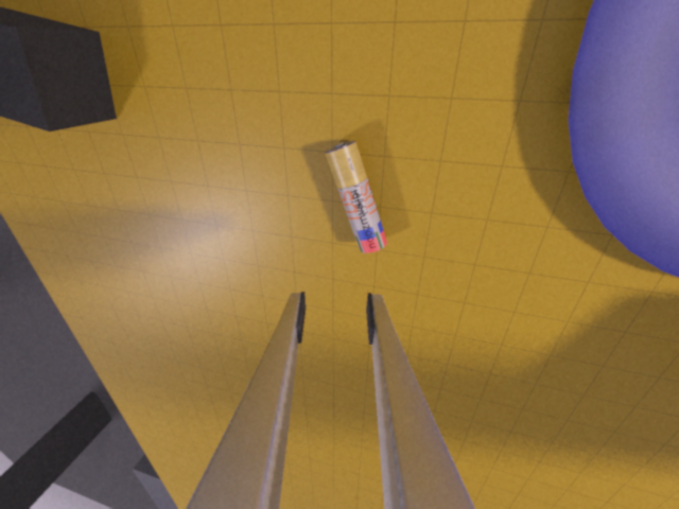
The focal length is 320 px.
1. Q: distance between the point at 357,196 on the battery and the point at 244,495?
approximately 14.7 centimeters
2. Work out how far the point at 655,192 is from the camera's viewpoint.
approximately 14.7 centimeters
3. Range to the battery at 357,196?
approximately 18.3 centimeters
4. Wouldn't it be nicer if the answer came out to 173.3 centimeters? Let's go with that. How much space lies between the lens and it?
approximately 18.3 centimeters
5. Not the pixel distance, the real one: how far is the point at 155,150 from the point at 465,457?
approximately 37.6 centimeters
